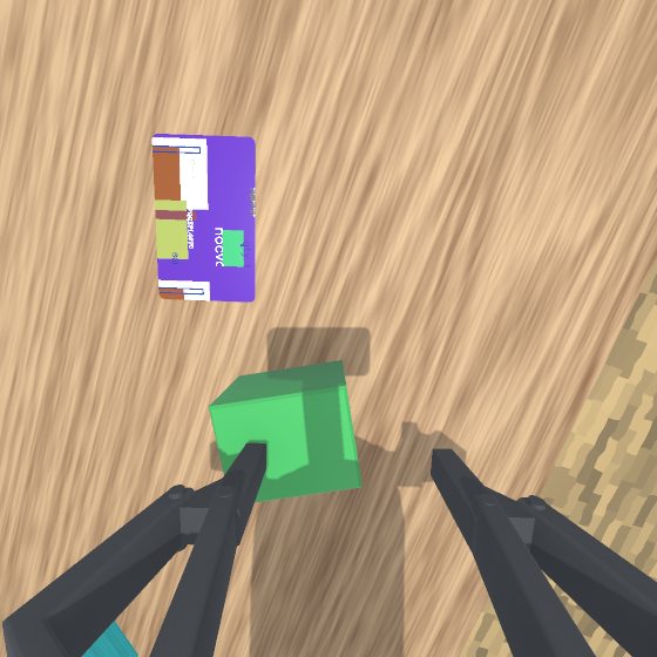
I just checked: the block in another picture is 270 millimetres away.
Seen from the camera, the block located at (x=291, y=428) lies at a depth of 128 millimetres.
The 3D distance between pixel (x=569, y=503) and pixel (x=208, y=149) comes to 1292 millimetres.
